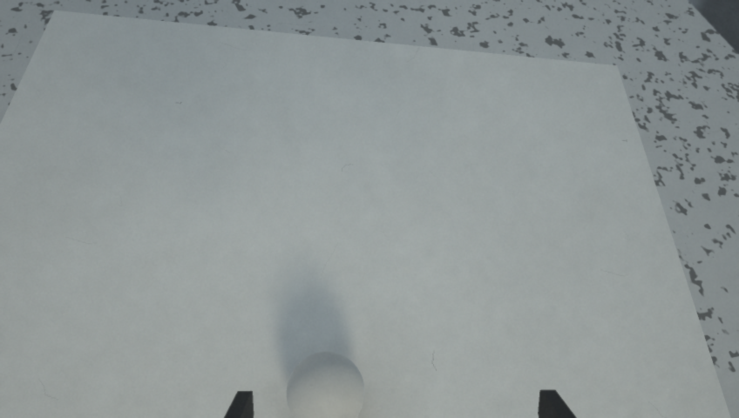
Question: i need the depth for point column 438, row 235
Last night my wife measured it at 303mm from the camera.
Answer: 303mm

